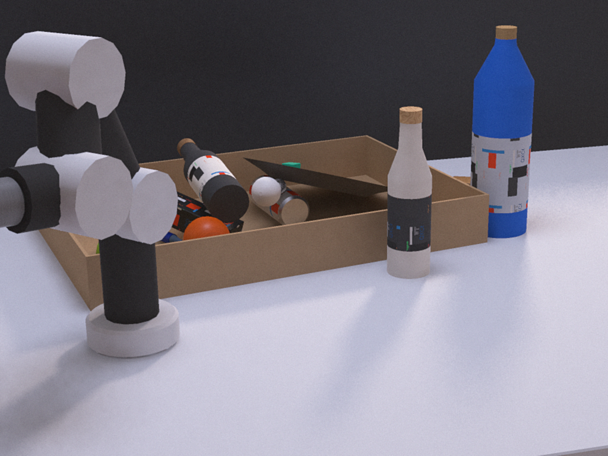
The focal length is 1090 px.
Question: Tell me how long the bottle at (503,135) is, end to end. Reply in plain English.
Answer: Approximately 0.31 m.

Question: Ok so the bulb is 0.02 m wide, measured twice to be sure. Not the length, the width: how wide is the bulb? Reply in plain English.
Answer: 0.02 m, as you mentioned.

